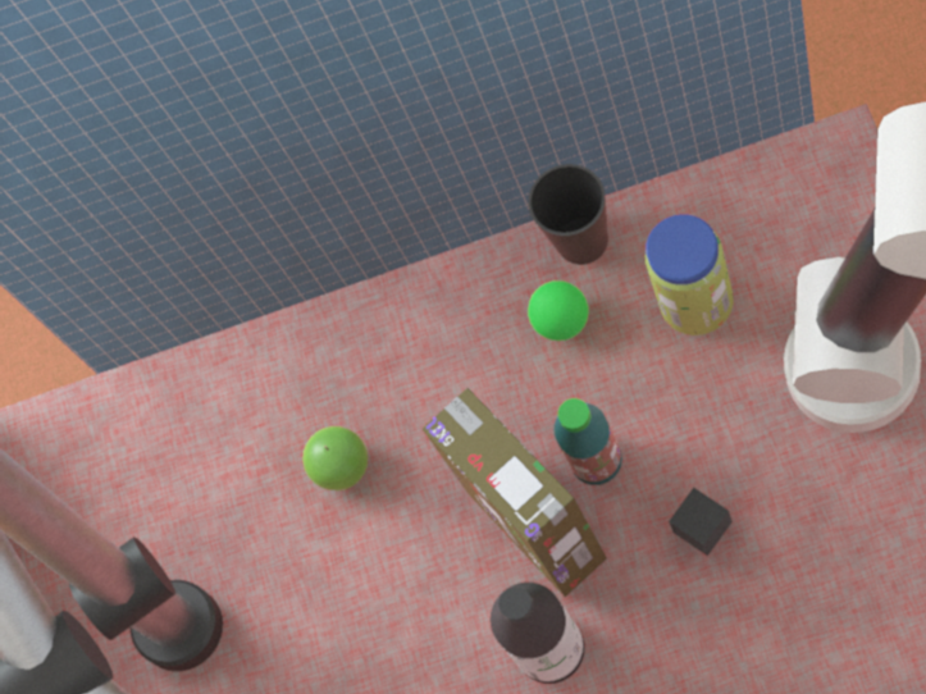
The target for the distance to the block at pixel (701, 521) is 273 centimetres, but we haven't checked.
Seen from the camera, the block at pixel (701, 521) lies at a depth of 210 centimetres.
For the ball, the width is 6 centimetres.
